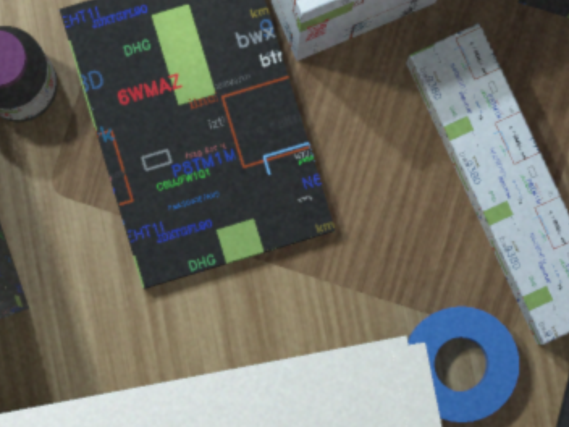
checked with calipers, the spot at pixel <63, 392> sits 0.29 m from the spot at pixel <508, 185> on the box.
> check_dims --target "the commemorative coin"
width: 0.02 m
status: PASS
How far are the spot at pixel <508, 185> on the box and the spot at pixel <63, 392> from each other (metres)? 0.29 m
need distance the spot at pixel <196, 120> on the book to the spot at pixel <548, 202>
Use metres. around 0.21 m
